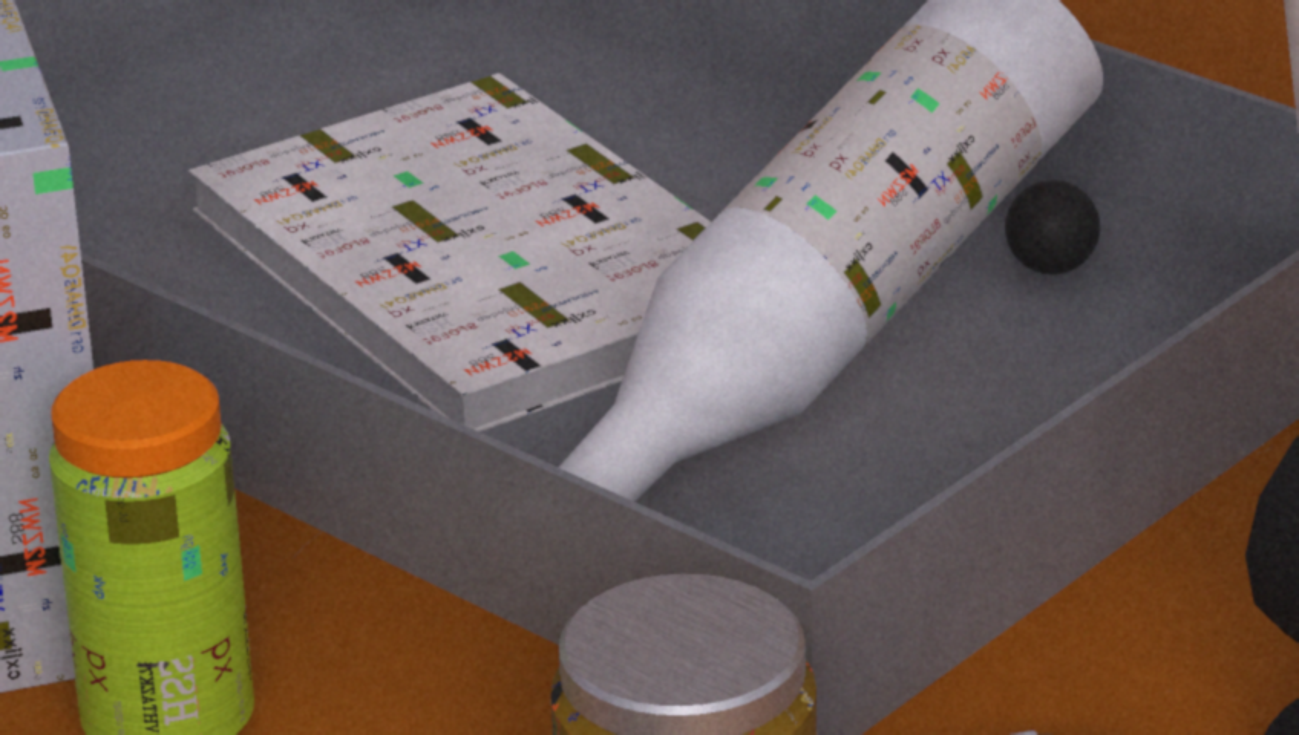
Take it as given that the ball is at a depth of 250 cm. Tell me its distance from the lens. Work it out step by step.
Distance from the camera ≈ 250.0 cm (from the question)
There's nothing to calculate: the depth is 250.0 cm.
